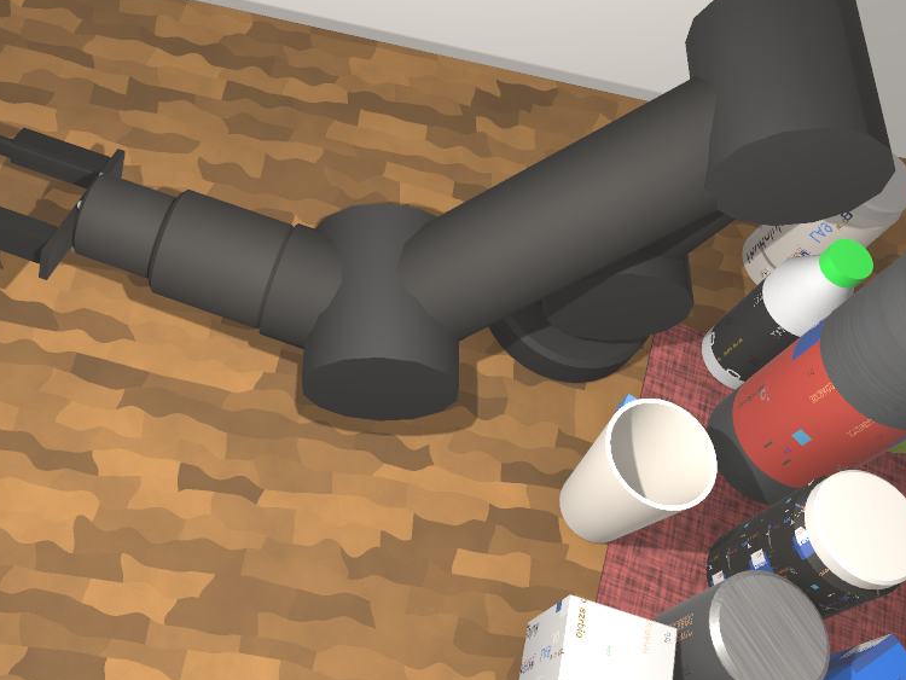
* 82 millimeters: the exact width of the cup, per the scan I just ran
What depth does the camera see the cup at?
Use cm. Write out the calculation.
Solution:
True size = 8.2 cm (your figure)
Endpoints: (611, 418), (655, 522)
Size in pixels = sqrt((655 - 611)**2 + (522 - 418)**2) = 113 px
Focal length ~ 1180 px
Depth = focal length * true size / size in pixels = 1180 * 8.2 / 113 = 85.6 cm
